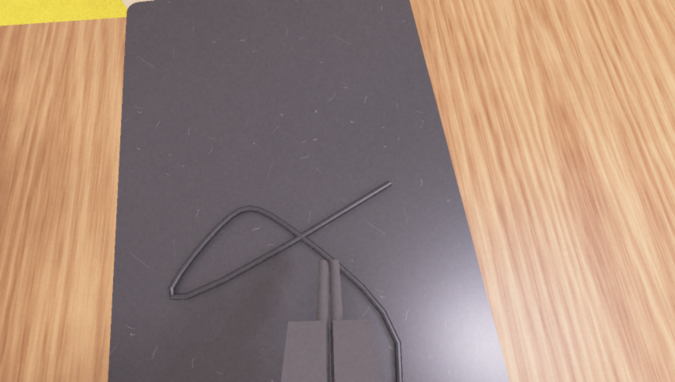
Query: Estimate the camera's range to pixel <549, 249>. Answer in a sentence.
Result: The distance from the camera to pixel <549, 249> is 23.3 cm.
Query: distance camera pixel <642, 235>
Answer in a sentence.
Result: Along the camera's viewing axis, pixel <642, 235> is 23.6 cm out.
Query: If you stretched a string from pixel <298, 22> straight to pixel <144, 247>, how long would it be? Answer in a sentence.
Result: The direct distance between pixel <298, 22> and pixel <144, 247> works out to 20.9 cm.
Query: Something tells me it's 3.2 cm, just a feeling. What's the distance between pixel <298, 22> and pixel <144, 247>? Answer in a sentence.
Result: A string stretched from pixel <298, 22> to pixel <144, 247> would measure 20.9 cm.
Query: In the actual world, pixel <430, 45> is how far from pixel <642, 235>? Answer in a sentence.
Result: Between pixel <430, 45> and pixel <642, 235>, the distance is 20.4 cm.
